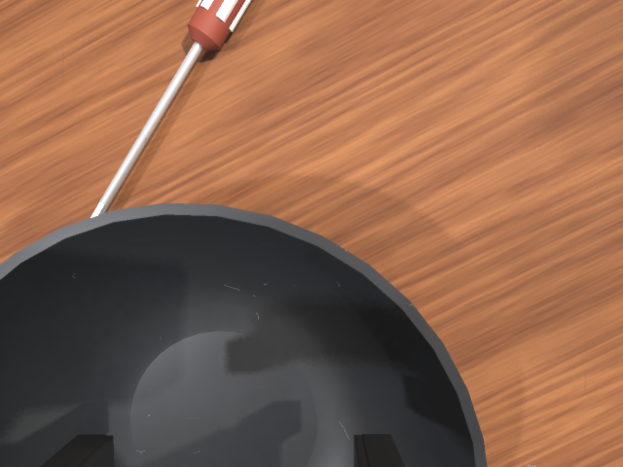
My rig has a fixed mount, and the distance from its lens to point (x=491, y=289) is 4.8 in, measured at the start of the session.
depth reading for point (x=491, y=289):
4.8 in
